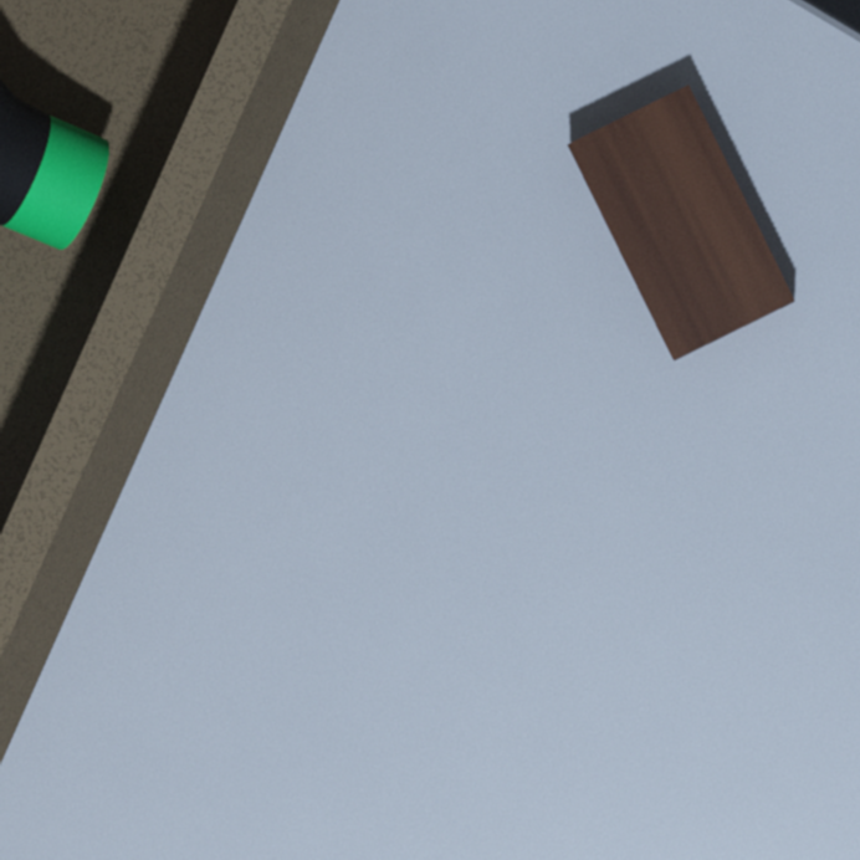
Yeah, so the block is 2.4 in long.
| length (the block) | 2.4 in |
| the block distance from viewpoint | 42.2 in |
